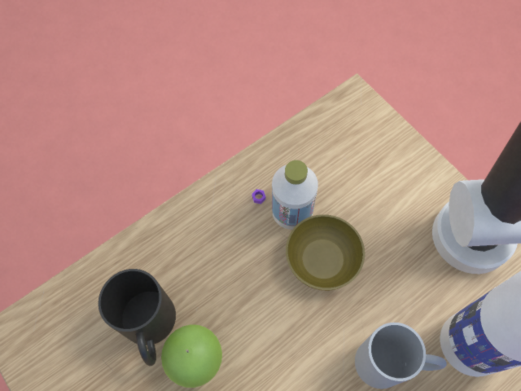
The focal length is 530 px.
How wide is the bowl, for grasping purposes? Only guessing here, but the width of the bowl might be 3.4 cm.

11.2 cm

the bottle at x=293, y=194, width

6 cm

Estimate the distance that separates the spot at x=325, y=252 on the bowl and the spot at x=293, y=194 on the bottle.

12.5 cm

